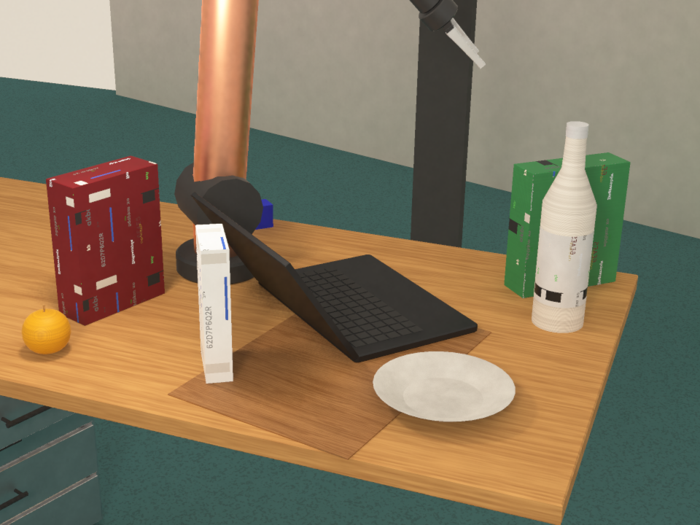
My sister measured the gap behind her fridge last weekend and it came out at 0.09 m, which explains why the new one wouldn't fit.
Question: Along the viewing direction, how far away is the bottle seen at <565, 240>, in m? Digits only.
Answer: 1.46

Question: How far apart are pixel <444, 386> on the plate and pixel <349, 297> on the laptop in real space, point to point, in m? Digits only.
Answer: 0.28

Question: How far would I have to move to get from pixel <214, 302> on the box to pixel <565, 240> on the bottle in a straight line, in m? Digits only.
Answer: 0.5

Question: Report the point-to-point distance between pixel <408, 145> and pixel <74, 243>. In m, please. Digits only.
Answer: 3.98

